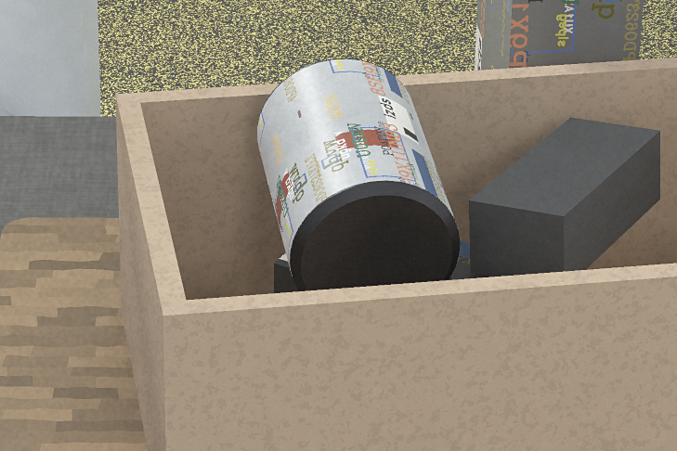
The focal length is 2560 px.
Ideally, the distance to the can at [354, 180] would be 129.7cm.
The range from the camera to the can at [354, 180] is 108.3cm.
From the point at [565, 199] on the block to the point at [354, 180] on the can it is 10.5cm.
